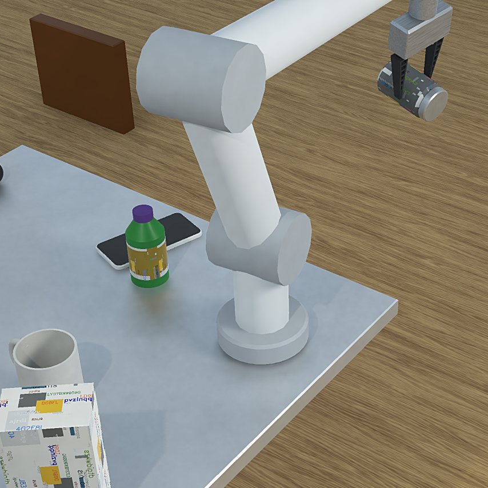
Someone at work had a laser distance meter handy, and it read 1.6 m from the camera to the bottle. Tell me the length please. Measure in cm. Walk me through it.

Depth ≈ 160.0 cm (your figure)
Endpoints: (141, 204), (151, 287)
Apparent size = sqrt((151 - 141)^2 + (287 - 204)^2) = 84 px
Focal length ≈ 1060 px
Actual size = depth * apparent size / focal length = 160.0 * 84 / 1060 = 12.7 cm
